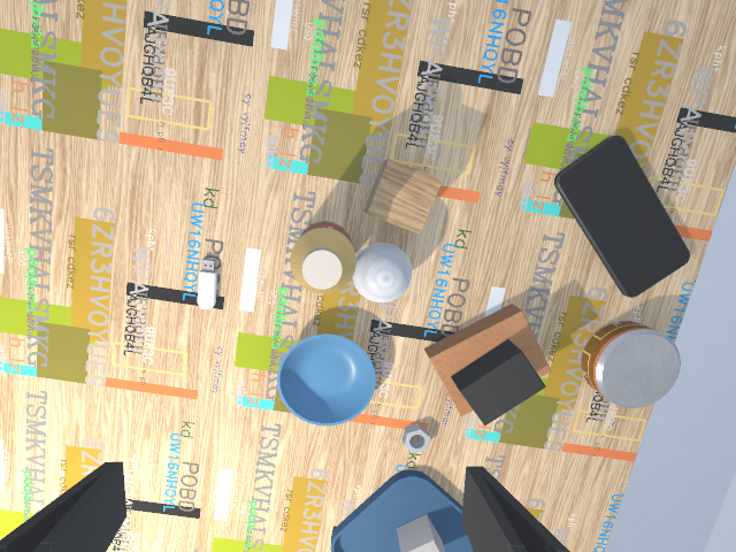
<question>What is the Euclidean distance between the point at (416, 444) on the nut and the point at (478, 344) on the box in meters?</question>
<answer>Around 0.14 m</answer>
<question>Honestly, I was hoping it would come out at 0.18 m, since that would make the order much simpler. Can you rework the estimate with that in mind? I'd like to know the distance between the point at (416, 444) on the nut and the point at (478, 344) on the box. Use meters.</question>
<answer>Around 0.14 m</answer>
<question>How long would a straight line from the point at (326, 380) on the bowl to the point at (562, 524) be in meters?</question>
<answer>Around 0.33 m</answer>
